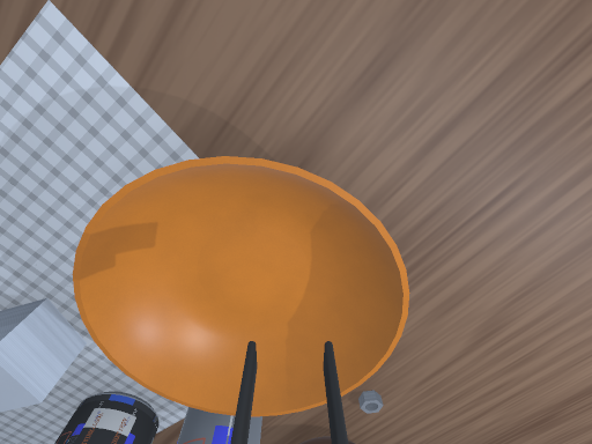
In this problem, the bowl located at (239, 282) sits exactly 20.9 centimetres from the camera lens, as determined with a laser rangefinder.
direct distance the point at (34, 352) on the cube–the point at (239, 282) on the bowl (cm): 14.3
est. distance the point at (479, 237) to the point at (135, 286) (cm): 22.4
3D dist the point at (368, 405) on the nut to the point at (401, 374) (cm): 4.5
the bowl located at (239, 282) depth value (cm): 20.9
